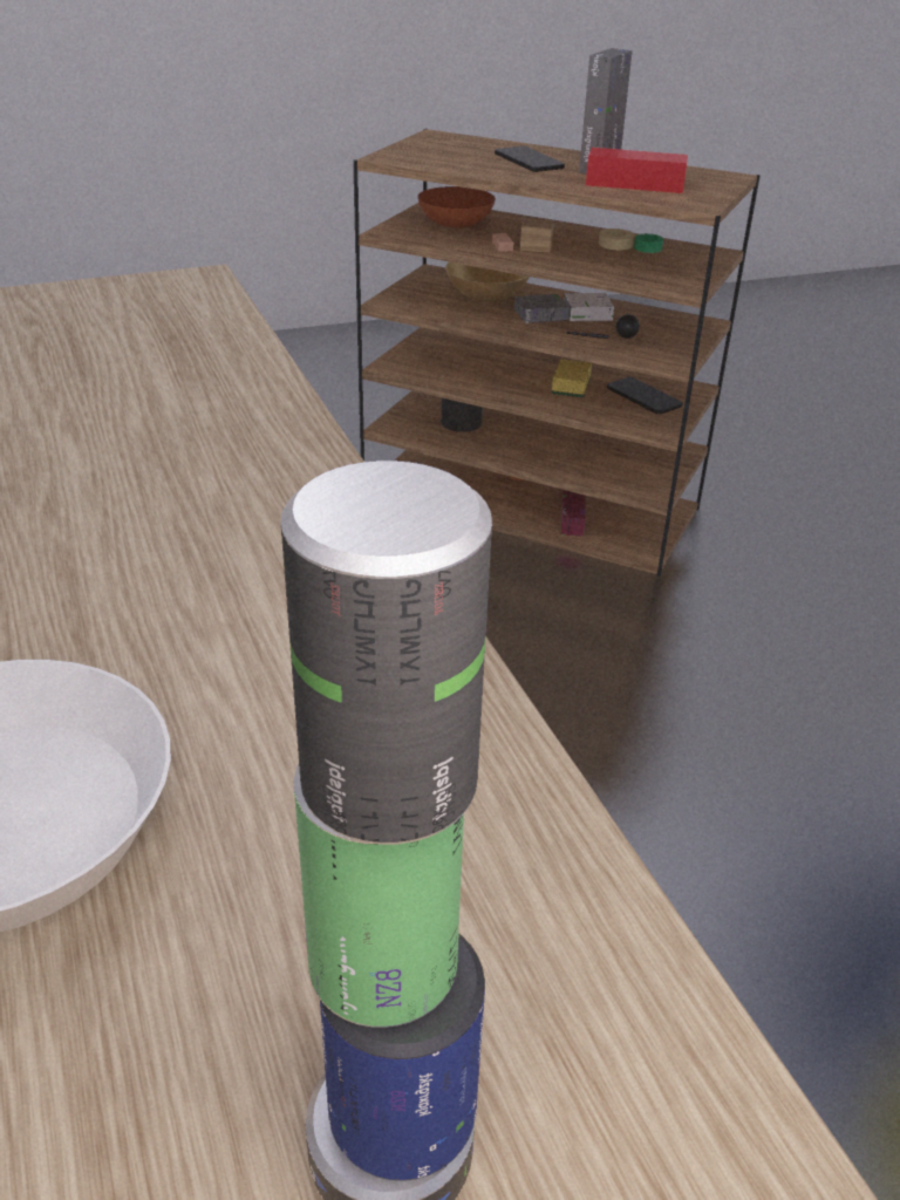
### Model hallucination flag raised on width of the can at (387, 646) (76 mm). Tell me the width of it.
approximately 63 mm

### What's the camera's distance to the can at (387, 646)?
approximately 332 mm

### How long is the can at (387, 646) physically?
approximately 132 mm

